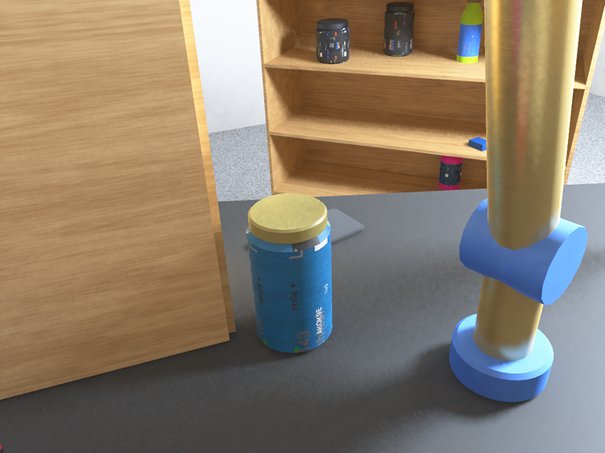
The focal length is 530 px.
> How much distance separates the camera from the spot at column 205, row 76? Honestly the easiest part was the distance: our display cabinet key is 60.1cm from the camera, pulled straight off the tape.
about 293.4cm
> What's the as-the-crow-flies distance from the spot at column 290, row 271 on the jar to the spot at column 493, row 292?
about 17.3cm
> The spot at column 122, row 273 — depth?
about 46.7cm
